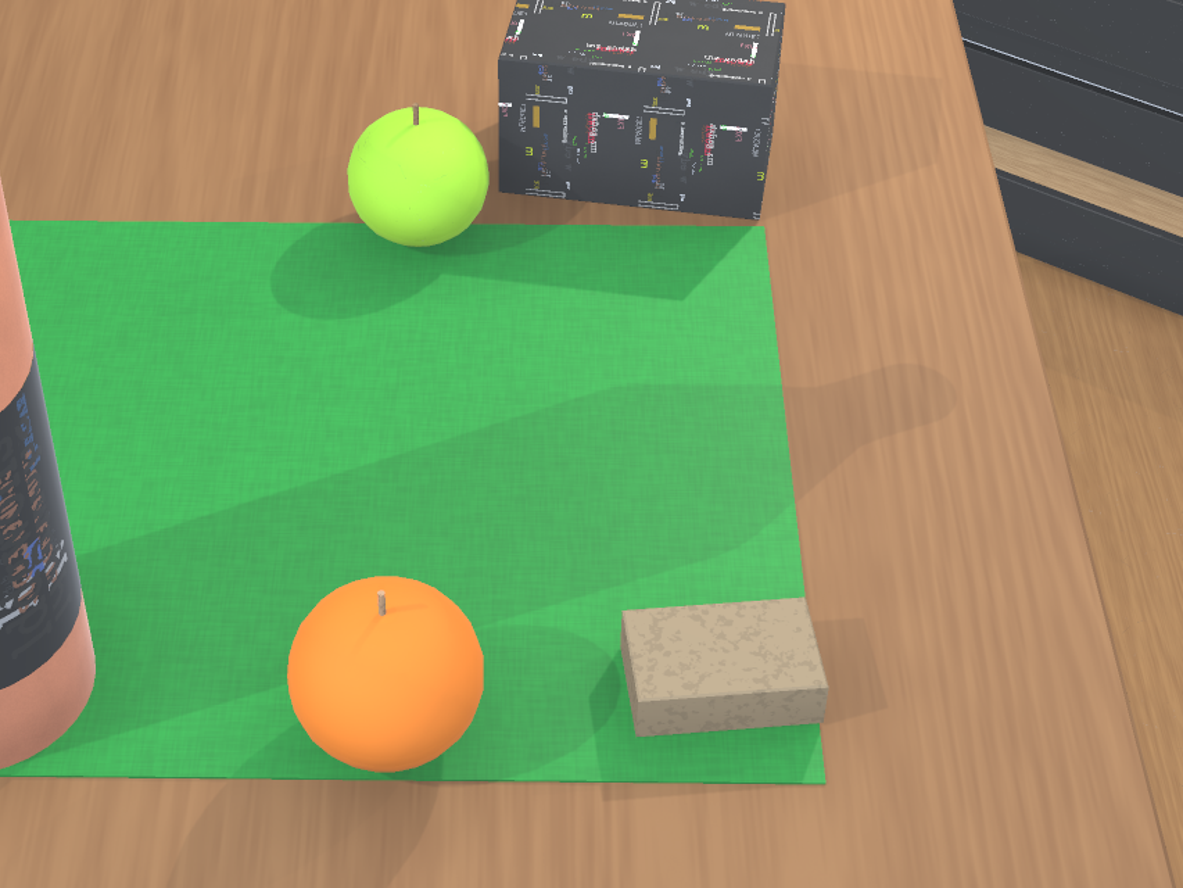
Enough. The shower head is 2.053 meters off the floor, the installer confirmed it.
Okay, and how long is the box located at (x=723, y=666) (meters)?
I make the box located at (x=723, y=666) about 0.07 meters.
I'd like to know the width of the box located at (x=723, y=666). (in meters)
Around 0.046 meters across.
